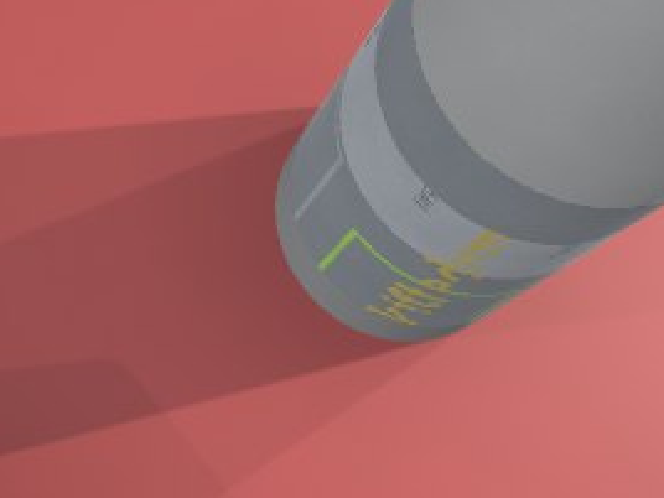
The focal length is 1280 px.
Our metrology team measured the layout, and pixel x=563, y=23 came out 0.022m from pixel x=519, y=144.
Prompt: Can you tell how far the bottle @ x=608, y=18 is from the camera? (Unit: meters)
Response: 0.177m from the camera.

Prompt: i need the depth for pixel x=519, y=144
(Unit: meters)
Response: The depth is 0.195m.

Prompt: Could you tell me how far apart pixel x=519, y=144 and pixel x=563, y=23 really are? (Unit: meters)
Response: 0.022m

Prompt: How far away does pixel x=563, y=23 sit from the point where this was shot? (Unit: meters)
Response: It's 0.18m away.

